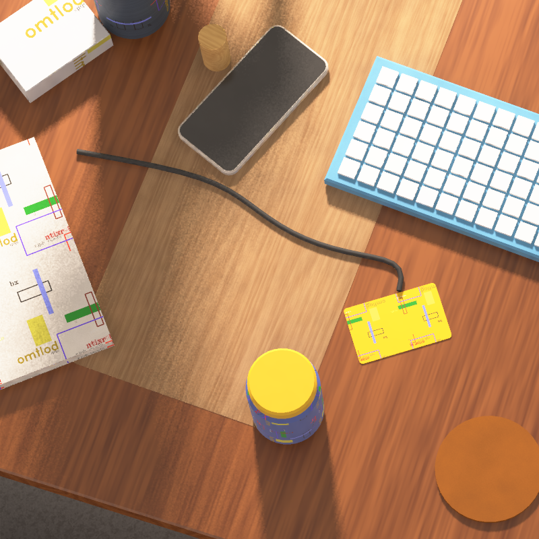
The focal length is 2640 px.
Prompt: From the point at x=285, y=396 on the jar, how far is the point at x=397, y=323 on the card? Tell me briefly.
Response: About 0.16 meters apart.

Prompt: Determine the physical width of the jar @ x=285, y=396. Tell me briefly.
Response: Around 0.07 meters, I'd say.

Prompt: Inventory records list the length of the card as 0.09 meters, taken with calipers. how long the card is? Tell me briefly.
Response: 0.09 meters end to end.

